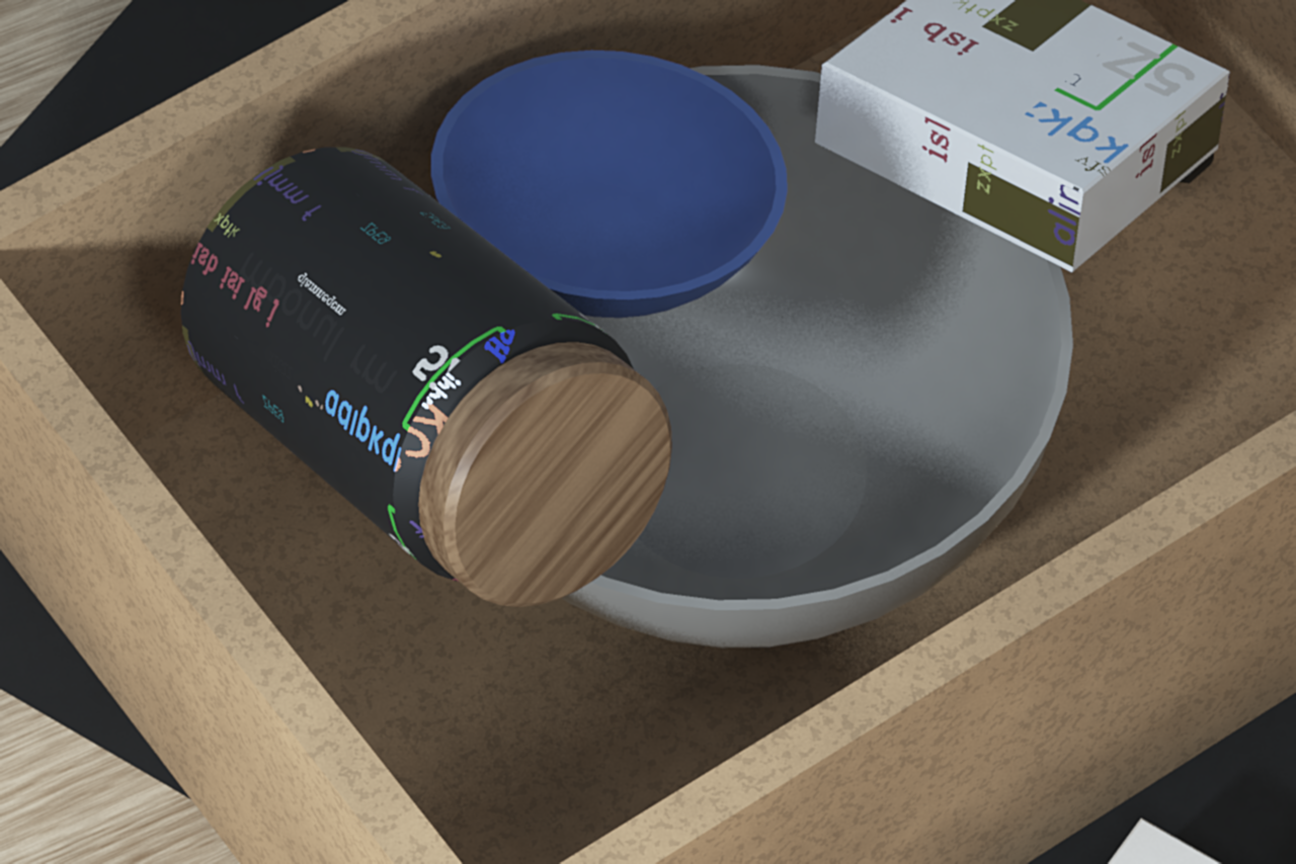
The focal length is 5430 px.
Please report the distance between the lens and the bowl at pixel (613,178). Maybe 1.46m.
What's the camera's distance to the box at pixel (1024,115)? Looks like 1.42m.
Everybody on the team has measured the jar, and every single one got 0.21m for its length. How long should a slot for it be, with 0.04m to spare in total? That comes to 0.25m.
